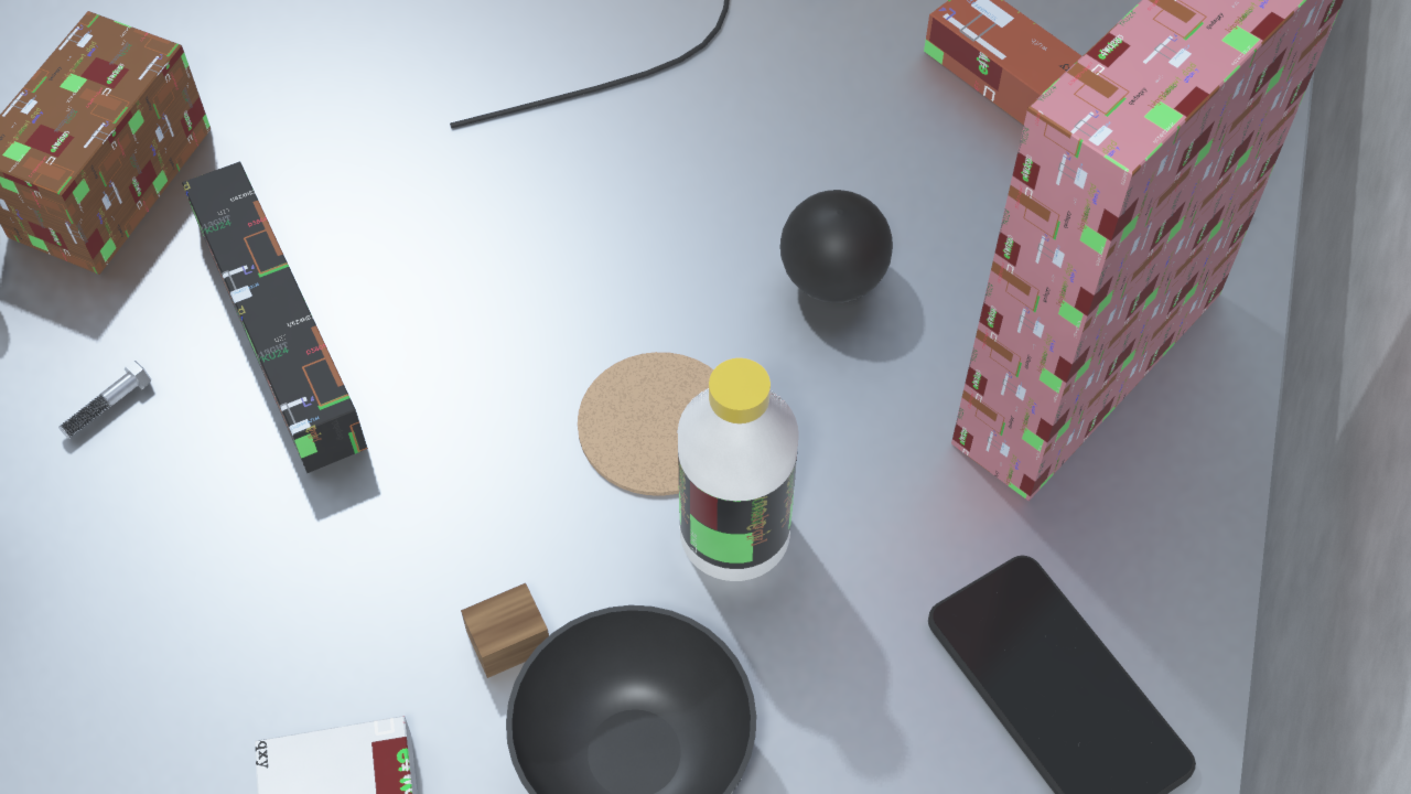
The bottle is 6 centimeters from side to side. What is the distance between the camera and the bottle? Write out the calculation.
Real size = 6.0 cm, as given
Edge pixels: (678, 469), (795, 469)
Apparent size = 795 - 678 = 117 px
Focal length ≈ 1840 px
Depth = focal length * real size / apparent size = 1840 * 6.0 / 117 = 94.4 cm
